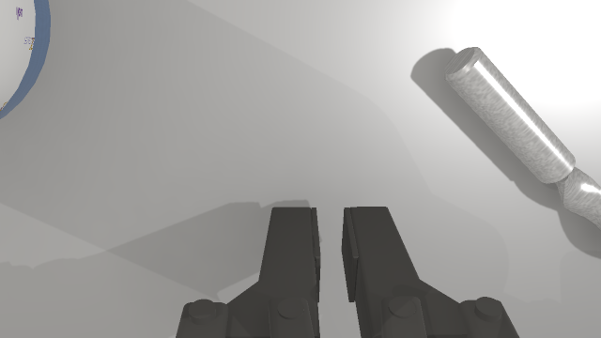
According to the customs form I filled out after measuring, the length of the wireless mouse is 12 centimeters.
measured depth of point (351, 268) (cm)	10.5
